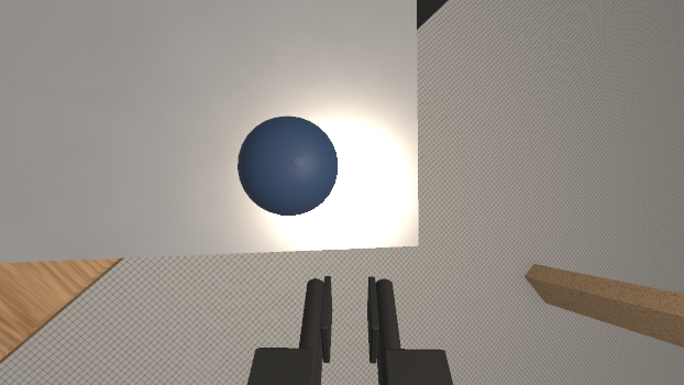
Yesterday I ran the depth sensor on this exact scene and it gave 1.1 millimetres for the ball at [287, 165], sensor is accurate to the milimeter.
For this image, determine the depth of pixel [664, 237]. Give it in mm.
1386 millimetres

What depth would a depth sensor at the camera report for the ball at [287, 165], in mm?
I think there's been a mix-up: it looks like 202 millimetres, not 1.1 millimetres.

